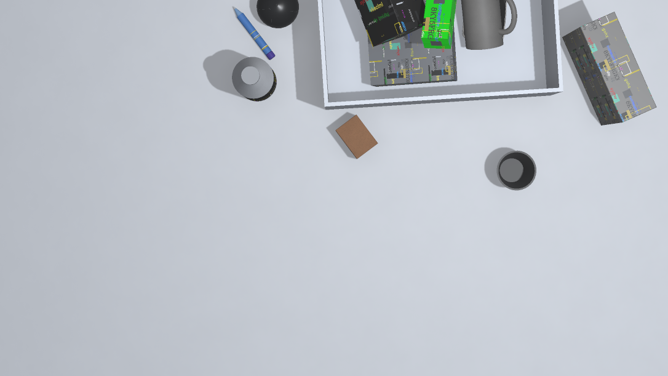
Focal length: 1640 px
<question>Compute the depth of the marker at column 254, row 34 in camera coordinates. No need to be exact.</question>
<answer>290 cm.</answer>
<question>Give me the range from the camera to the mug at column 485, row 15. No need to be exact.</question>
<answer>283 cm.</answer>
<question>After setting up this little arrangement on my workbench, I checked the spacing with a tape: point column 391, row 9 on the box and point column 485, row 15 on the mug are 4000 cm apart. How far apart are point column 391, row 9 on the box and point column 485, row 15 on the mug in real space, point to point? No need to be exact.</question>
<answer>About 19 cm, going by the photo. Is 4000 cm a typo?</answer>
